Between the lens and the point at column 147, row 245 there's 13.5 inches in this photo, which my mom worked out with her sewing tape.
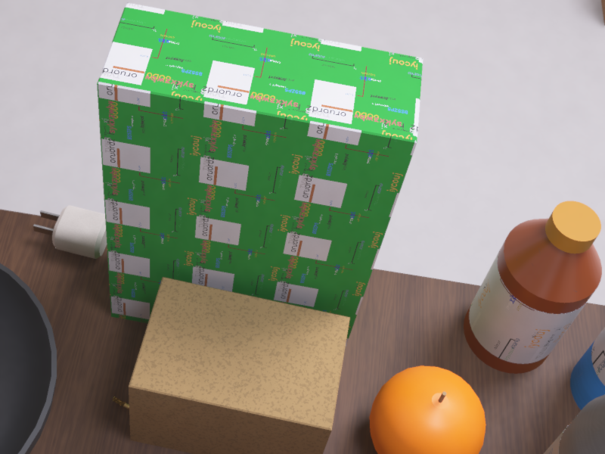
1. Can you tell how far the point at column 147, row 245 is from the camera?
13.5 inches.
